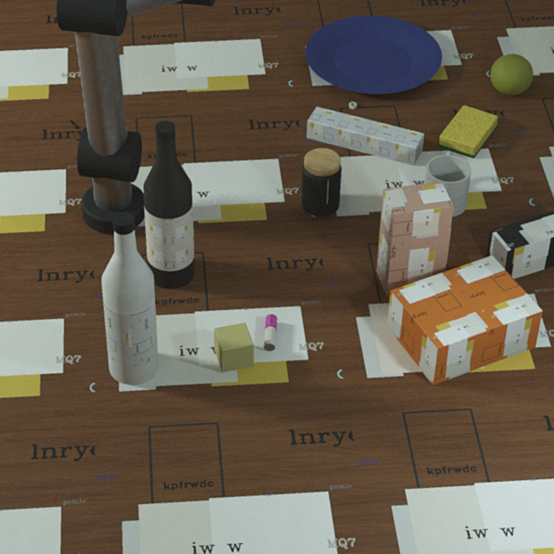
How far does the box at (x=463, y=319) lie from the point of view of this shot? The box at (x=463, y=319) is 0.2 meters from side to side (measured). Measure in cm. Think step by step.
Real span = 20.0 cm, as given
Edges: (399, 342), (527, 295)
Apparent span = sqrt((527 - 399)^2 + (342 - 295)^2) = 136 px
Focal length ≈ 1500 px
Distance = focal length * real span / apparent span = 1500 * 20.0 / 136 = 220.6 cm
